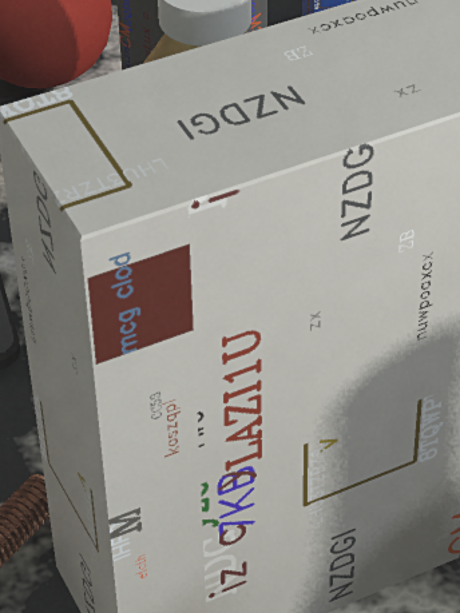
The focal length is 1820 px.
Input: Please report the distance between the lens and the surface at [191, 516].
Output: about 56 centimeters
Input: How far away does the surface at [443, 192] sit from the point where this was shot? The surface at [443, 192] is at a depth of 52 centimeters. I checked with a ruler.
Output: 52 centimeters
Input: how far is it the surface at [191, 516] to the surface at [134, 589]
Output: about 3.2 centimeters
